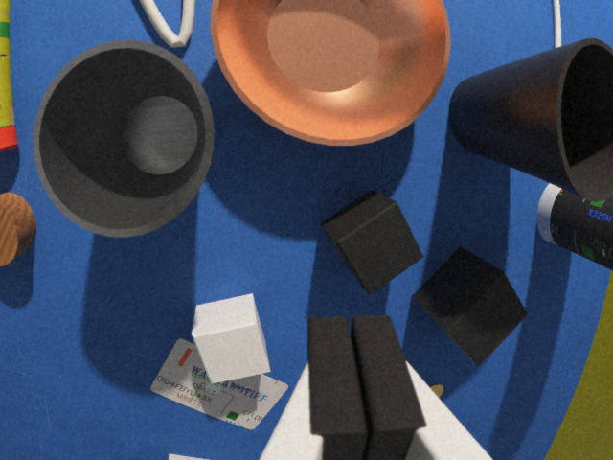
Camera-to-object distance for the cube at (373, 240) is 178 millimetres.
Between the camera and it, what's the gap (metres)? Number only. 0.178
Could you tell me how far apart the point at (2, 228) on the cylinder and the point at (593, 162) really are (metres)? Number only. 0.33
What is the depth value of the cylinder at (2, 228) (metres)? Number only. 0.149
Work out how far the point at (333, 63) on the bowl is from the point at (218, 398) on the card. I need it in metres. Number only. 0.231
